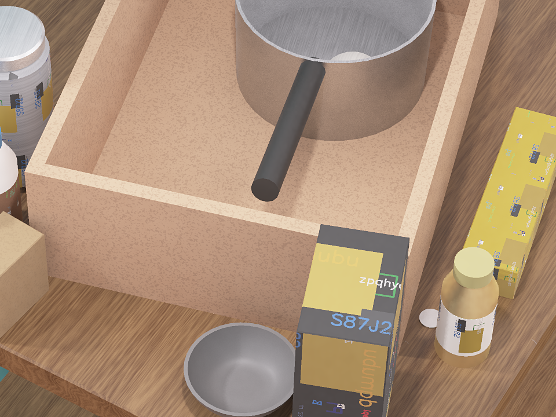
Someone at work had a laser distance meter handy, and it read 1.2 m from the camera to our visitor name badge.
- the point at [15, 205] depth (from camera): 1.7 m.
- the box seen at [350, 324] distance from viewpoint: 1.5 m.
